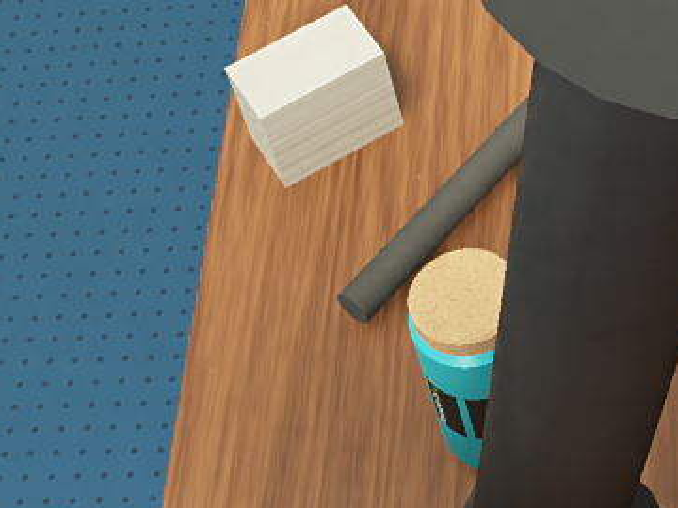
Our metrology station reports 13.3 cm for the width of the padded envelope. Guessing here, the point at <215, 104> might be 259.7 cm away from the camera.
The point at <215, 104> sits 228.4 cm from the camera.
